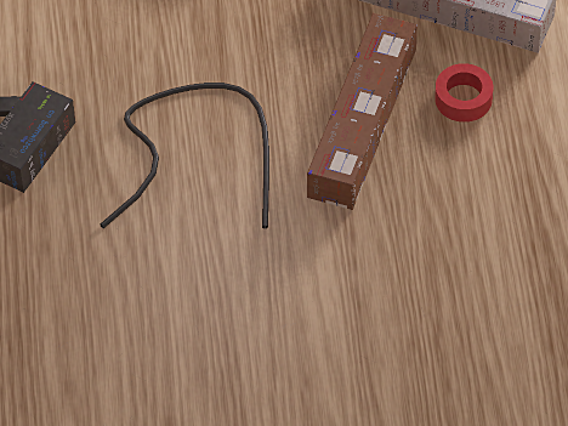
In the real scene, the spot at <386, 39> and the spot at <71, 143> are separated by 1 ft, point to point.
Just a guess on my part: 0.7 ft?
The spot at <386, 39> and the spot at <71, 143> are 1 ft apart.
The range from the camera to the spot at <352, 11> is 8.7 ft.
